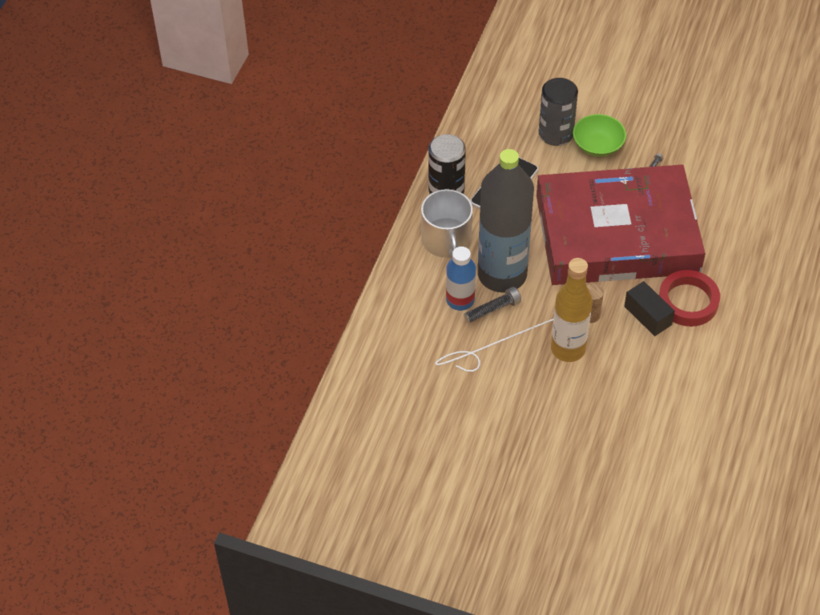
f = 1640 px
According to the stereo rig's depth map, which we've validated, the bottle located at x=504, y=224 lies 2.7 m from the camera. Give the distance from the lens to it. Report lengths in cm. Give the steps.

Distance ≈ 270.0 cm (given)
So the depth is 270.0 cm.
